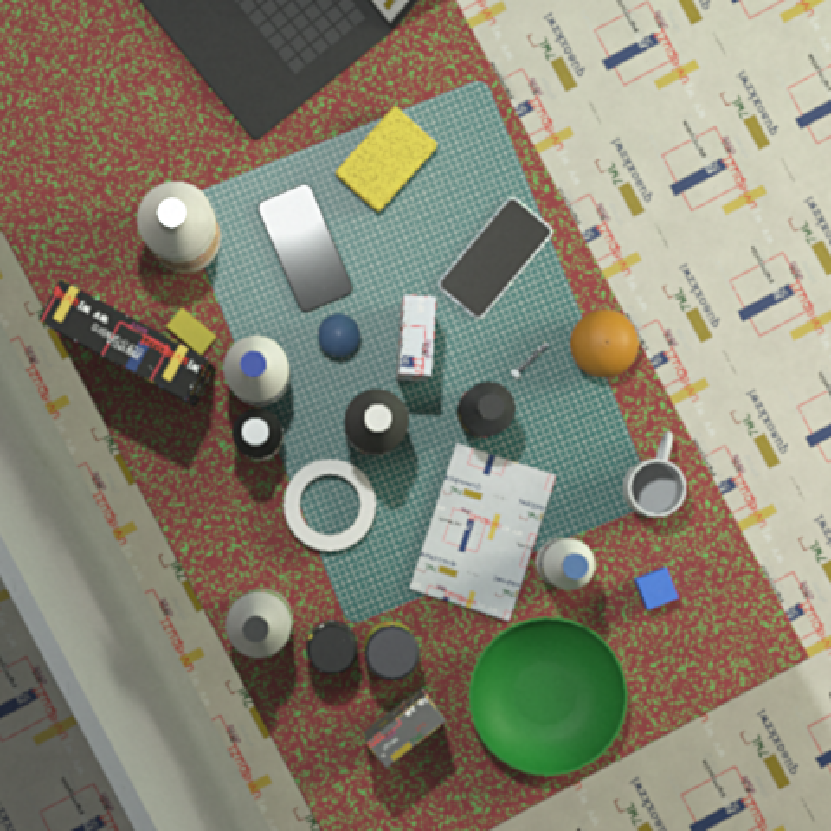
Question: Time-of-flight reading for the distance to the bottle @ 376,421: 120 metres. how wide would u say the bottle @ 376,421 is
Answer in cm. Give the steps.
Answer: 120 metres can't be right, so I'll go by the picture.
Distance from the camera ≈ 345.0 cm
Endpoints: (352, 445), (398, 399)
Size in the image = √((398 - 352)² + (445 - 399)²) = 65 px
Focal length ≈ 2960 px
Physical size = distance from the camera · size in the image / focal length = 345.0 · 65 / 2960 = 7.6 cm
